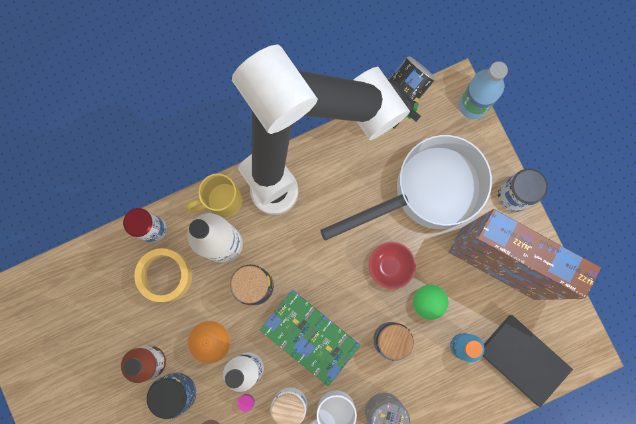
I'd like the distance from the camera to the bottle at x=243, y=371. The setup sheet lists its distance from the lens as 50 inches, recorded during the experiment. 50 inches
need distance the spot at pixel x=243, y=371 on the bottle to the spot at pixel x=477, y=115 25.3 inches
